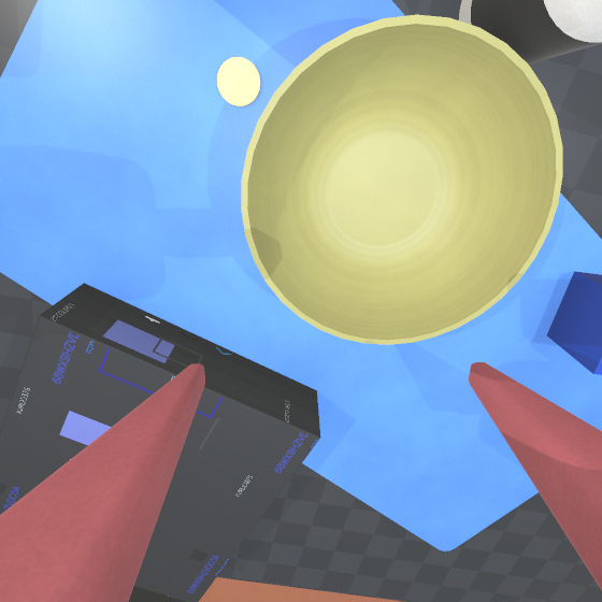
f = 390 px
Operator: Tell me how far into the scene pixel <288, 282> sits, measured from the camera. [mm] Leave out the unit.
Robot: 210
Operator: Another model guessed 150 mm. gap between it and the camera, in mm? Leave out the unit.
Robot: 210
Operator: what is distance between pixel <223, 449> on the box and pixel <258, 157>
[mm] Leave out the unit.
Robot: 169
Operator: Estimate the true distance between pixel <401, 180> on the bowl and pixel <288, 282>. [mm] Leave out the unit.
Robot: 85
